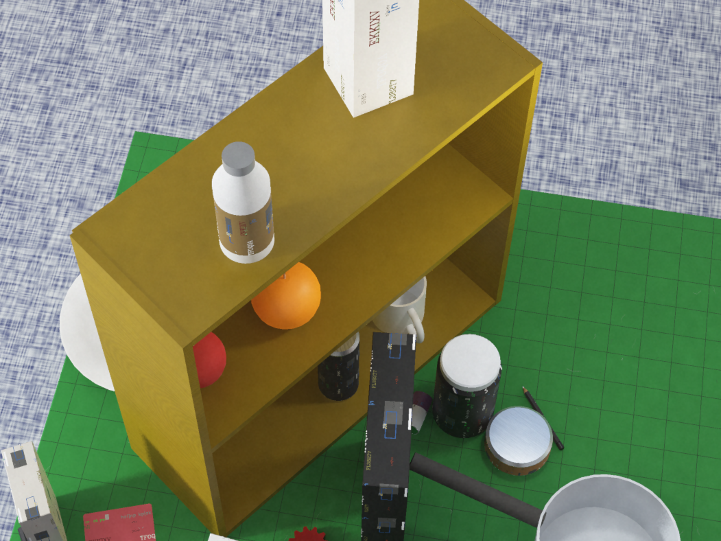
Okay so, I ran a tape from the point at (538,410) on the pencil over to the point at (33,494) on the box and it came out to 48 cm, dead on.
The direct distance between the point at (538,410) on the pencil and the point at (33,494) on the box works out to 48 cm.
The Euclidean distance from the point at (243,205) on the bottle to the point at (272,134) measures 14 cm.
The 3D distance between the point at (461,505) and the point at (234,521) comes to 21 cm.
